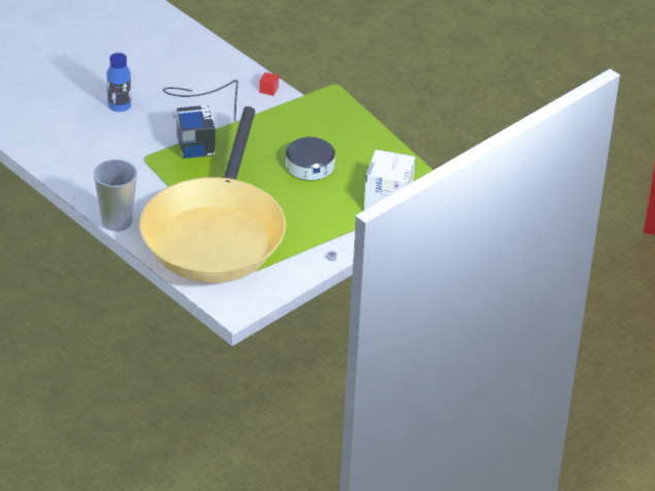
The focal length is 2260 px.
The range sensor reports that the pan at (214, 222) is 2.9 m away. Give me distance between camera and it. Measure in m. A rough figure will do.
2.9 m

